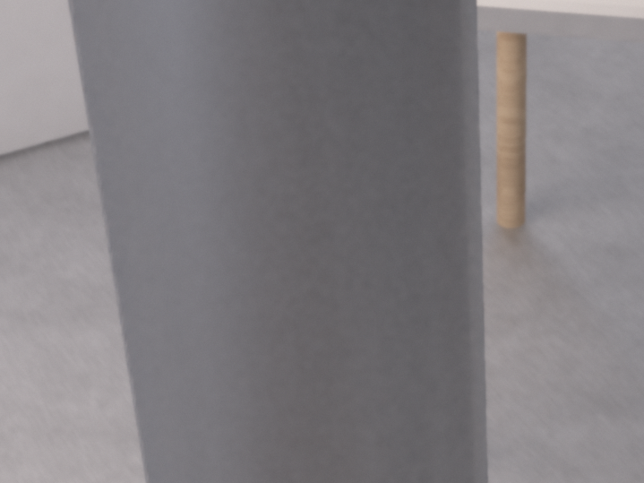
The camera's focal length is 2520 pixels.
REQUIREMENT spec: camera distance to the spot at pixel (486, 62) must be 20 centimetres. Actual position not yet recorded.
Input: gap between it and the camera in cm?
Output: Maybe 273.1 centimetres.
